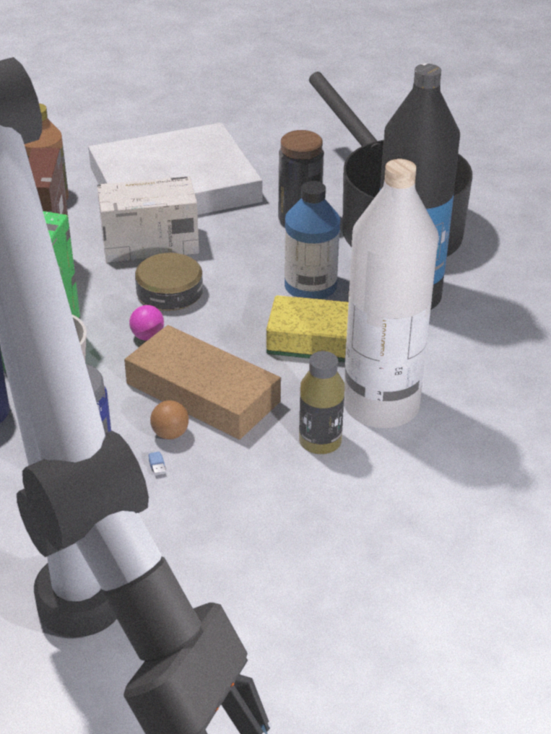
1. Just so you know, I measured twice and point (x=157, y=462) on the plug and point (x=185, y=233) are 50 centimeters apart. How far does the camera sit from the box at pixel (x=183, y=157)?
The depth is 221.1 centimeters.
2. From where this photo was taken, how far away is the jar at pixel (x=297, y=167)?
That's 203.2 centimeters.
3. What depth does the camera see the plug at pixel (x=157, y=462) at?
167.1 centimeters.
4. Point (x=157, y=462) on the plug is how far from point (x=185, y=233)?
It comes to 50 centimeters.
